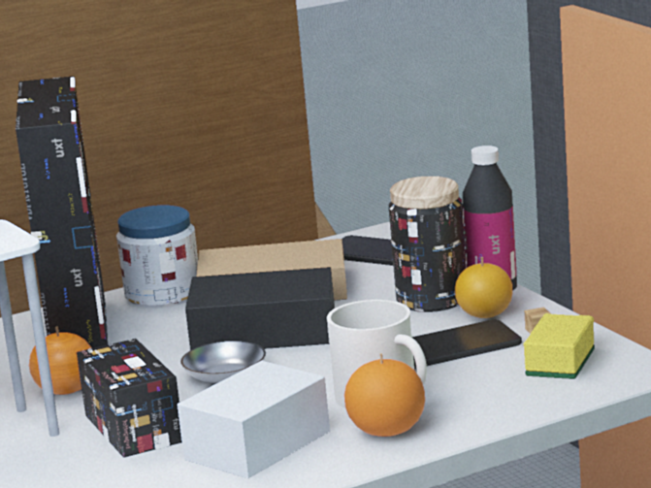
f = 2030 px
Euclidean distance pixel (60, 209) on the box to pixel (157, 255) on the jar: 0.22 m
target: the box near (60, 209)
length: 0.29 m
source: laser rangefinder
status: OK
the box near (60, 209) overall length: 0.29 m
